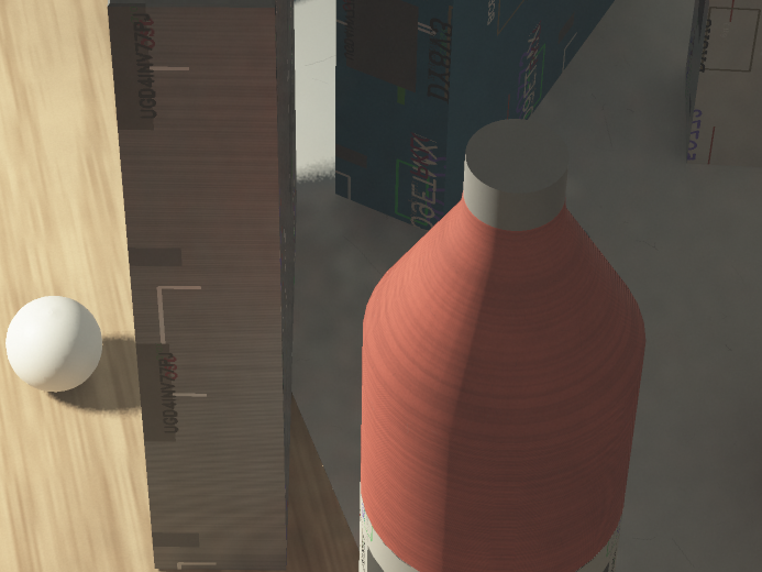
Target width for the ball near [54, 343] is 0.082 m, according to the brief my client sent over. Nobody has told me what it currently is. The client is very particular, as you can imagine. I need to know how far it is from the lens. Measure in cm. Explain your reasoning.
Actual size ~ 3.9 cm
Opposite edges: (6, 343), (101, 343)
Size in the image = 101 - 6 = 95 px
Focal length ~ 2730 px
Depth = focal length * actual size / size in the image = 2730 * 3.9 / 95 = 112.1 cm
